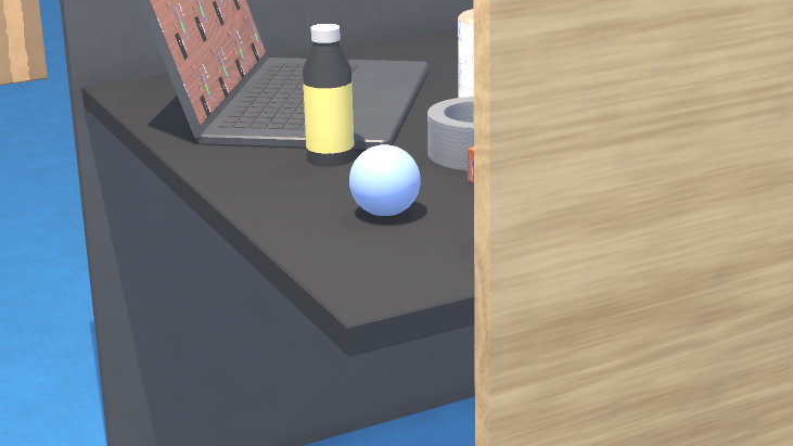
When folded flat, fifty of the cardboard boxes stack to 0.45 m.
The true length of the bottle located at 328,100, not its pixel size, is 0.15 m.
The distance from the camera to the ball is 1.37 m.
